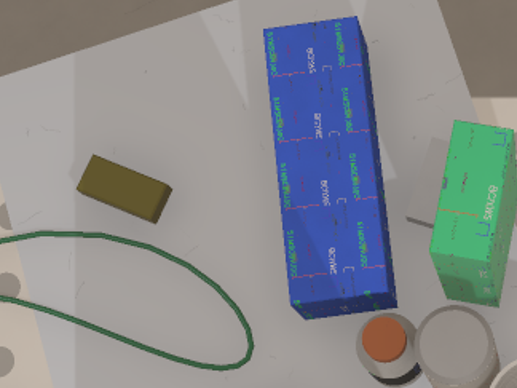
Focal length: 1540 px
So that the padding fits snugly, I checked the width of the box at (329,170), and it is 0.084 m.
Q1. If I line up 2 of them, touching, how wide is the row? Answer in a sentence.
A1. That comes to 0.168 m.

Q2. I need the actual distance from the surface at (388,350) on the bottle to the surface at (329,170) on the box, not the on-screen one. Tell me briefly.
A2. 0.165 m

